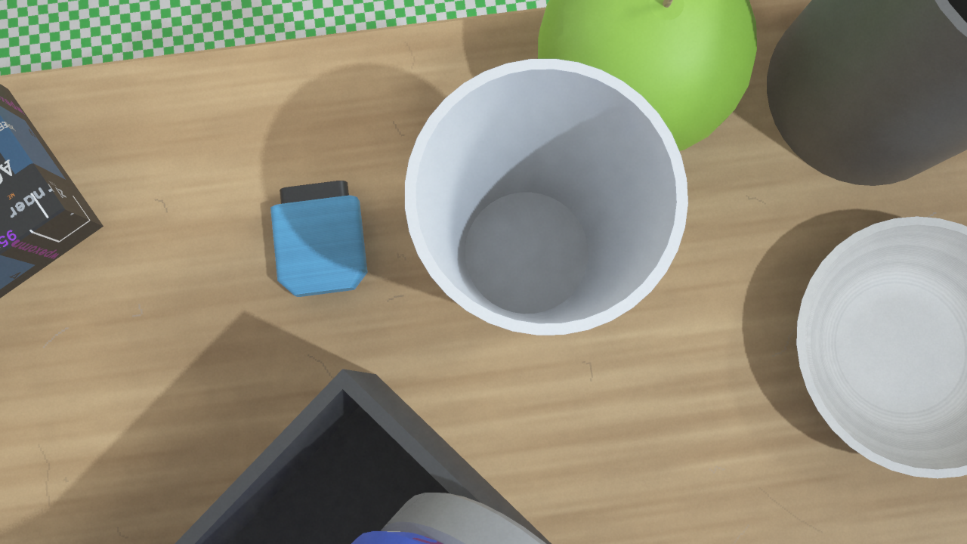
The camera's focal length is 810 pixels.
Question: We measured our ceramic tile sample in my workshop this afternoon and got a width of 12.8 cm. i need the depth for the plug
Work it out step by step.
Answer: Real span ≈ 3.3 cm
Opposite edges: (274, 243), (362, 233)
Apparent span = sqrt((362 - 274)^2 + (243 - 233)^2) = 89 px
Depth = focal length * real span / apparent span = 810 * 3.3 / 89 = 30.0 cm
